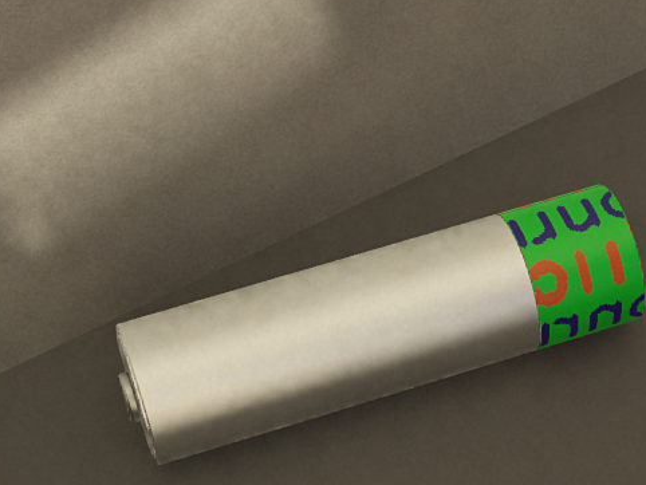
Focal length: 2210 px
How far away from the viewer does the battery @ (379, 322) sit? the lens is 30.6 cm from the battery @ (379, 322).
30.6 cm

